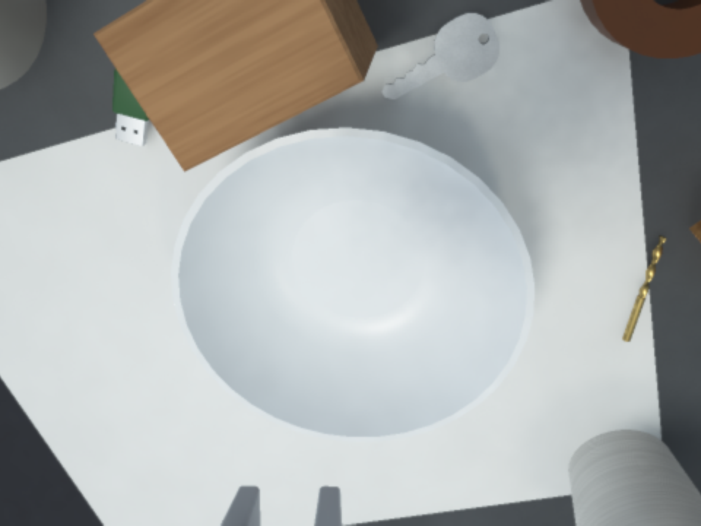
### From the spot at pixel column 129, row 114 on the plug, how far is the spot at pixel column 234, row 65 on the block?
97 millimeters

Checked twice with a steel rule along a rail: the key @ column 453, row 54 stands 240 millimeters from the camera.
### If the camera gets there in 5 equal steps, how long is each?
48 millimeters

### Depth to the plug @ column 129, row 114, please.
260 millimeters

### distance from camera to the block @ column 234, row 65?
178 millimeters

